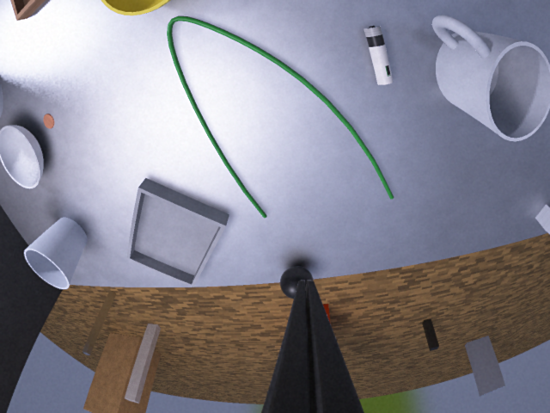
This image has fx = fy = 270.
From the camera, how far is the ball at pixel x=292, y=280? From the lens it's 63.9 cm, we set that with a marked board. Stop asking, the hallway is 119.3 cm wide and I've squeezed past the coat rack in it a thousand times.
63.9 cm from the camera.
